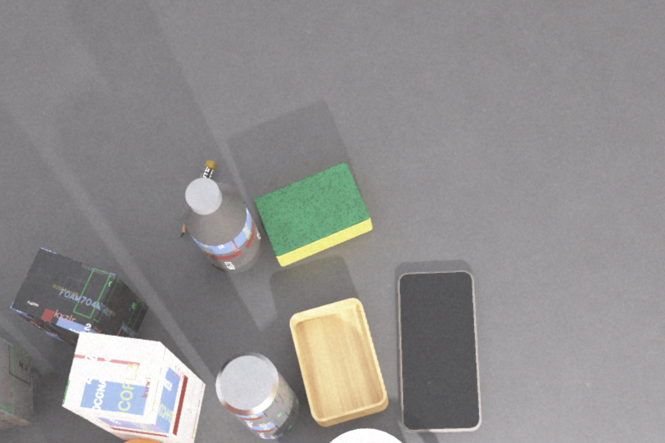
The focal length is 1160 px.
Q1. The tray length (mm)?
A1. ~113 mm

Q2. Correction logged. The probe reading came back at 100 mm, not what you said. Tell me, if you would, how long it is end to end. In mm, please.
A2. 100 mm

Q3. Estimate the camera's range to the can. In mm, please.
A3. ~846 mm

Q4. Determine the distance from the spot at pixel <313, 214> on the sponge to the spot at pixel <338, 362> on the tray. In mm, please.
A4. ~127 mm

